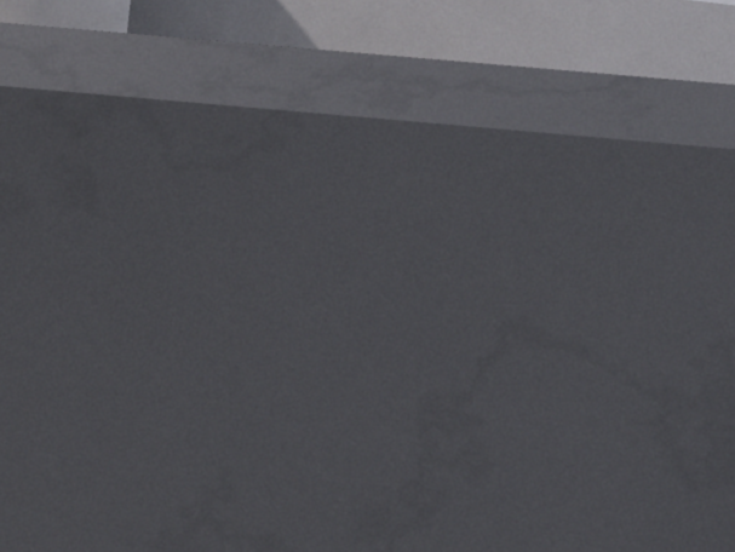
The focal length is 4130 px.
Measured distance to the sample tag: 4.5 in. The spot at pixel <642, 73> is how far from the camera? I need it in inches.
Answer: Roughly 45.6 in from the viewpoint.
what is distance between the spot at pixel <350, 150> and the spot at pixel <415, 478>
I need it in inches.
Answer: 2.4 in
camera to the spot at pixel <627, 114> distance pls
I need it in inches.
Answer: About 24.9 in from the camera.
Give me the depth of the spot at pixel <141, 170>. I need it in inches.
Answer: Depth: 25.3 in.
